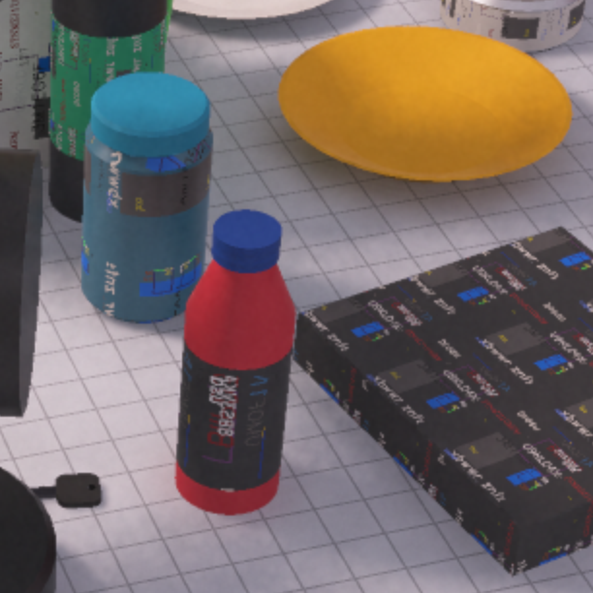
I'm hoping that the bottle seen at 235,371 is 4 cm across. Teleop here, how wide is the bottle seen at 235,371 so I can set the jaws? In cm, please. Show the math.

Depth ~ 108.8 cm
Endpoints: (183, 357), (289, 367)
Apparent span = sqrt((289 - 183)**2 + (367 - 357)**2) = 106 px
Focal length ~ 2420 px
Real span = depth * apparent span / focal length = 108.8 * 106 / 2420 = 4.8 cm
